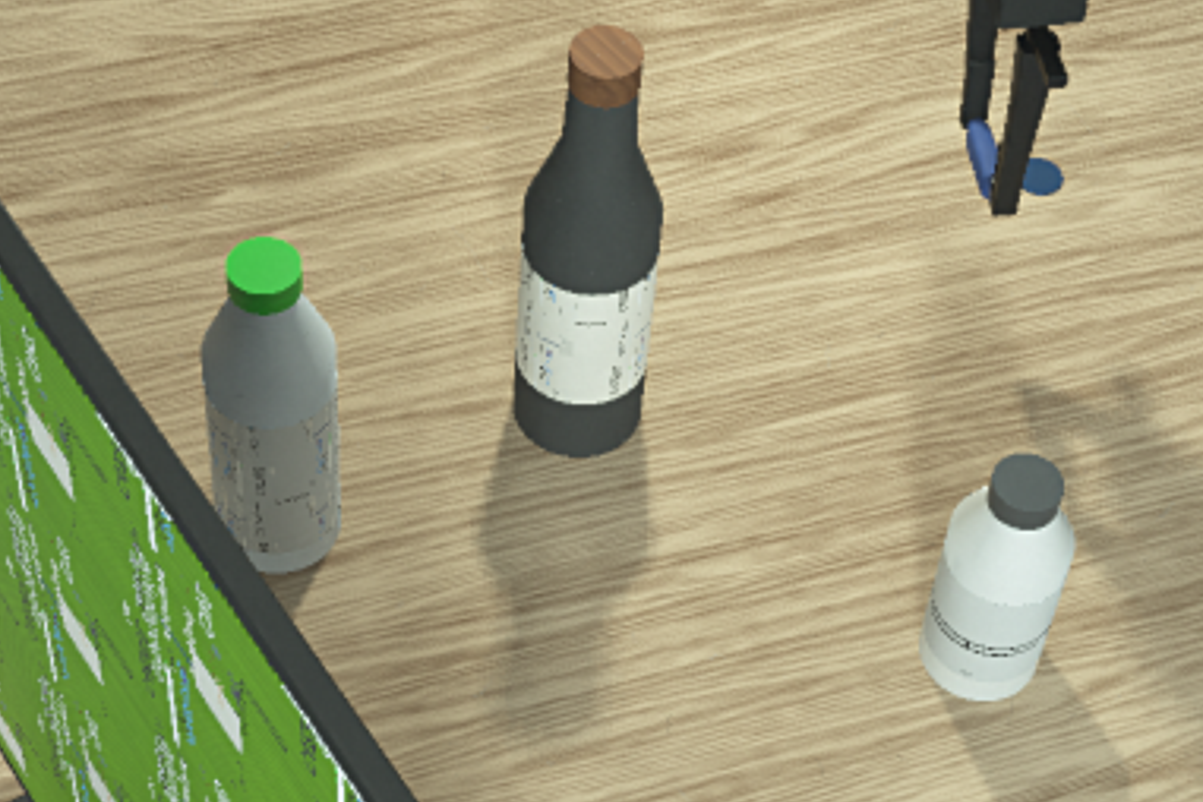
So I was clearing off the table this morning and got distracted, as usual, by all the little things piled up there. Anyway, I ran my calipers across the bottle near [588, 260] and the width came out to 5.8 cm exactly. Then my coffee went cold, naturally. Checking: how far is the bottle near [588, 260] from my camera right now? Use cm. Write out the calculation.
Real size ≈ 5.8 cm (from the question)
Edges: (521, 237), (657, 245)
Size in pixels = √((657 - 521)² + (245 - 237)²) = 136 px
Focal length ≈ 2770 px
Depth = focal length × real size / size in pixels = 2770 × 5.8 / 136 = 118.1 cm
